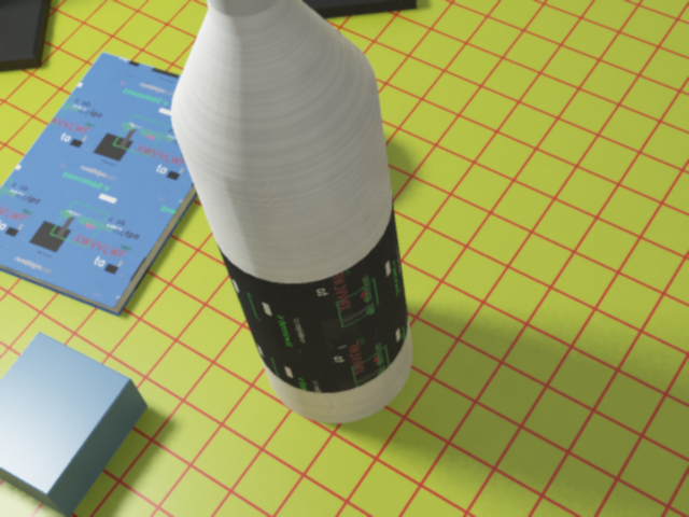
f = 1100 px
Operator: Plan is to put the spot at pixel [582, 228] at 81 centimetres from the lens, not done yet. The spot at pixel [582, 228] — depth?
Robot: about 68.7 centimetres
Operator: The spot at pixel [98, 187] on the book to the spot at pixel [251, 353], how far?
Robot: about 16.5 centimetres
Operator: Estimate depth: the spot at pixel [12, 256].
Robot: about 71.1 centimetres
